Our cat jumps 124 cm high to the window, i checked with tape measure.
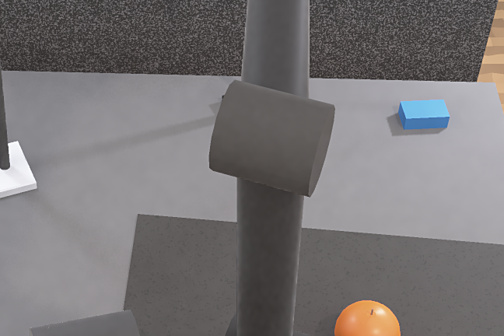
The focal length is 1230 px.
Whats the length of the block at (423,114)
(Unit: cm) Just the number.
7
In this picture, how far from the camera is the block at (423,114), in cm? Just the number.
181
